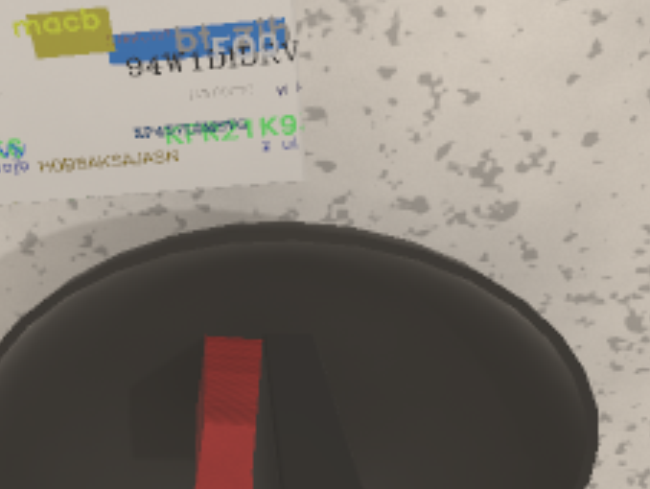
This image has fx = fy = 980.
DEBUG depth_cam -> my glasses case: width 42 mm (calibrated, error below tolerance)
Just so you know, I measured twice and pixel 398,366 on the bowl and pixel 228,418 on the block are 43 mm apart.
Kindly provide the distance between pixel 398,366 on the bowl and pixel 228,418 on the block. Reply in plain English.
The distance from pixel 398,366 on the bowl to pixel 228,418 on the block is 43 mm.
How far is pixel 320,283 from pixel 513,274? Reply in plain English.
Between pixel 320,283 and pixel 513,274, the distance is 39 mm.
